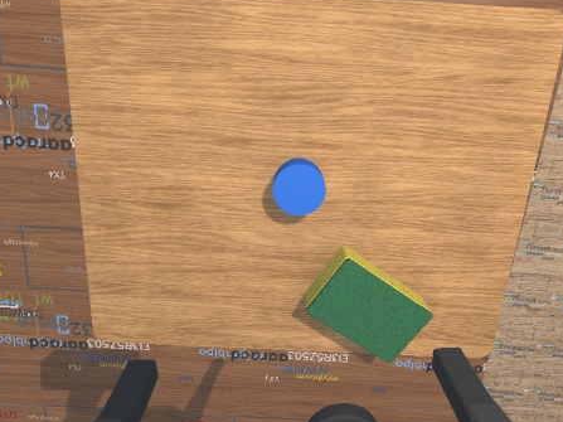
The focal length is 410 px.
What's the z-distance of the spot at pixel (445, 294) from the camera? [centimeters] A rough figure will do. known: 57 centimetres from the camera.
57
